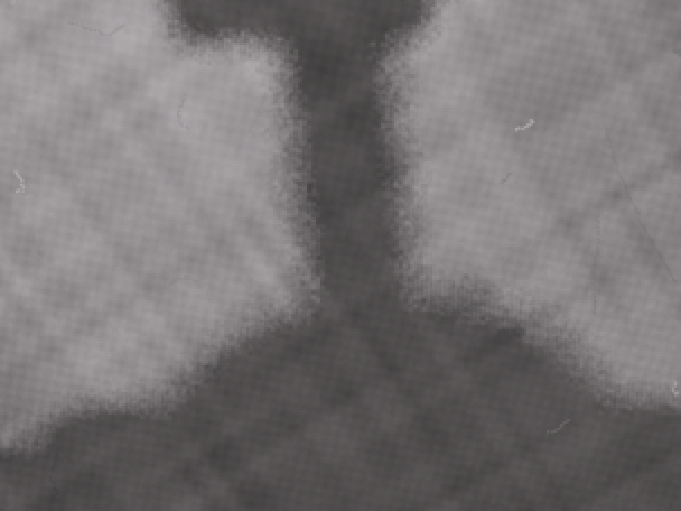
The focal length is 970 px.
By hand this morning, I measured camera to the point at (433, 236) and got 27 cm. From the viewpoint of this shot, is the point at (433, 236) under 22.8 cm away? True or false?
false
